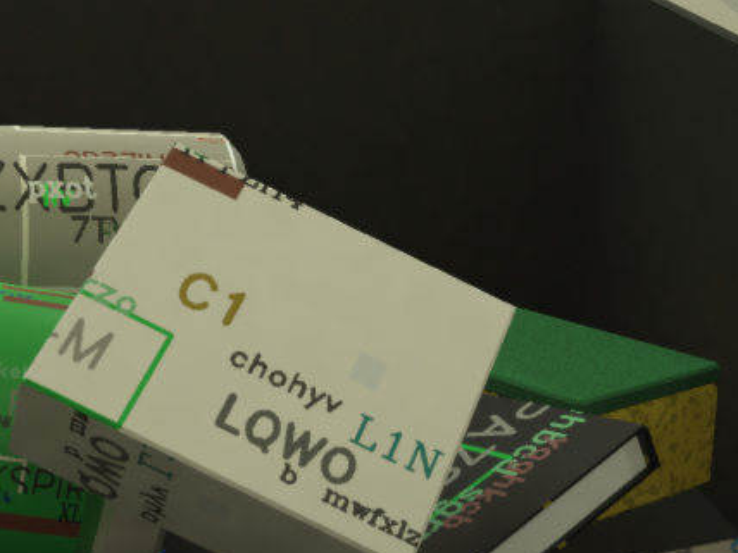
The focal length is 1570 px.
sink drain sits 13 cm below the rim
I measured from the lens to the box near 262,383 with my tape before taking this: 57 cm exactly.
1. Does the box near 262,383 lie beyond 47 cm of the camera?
Yes
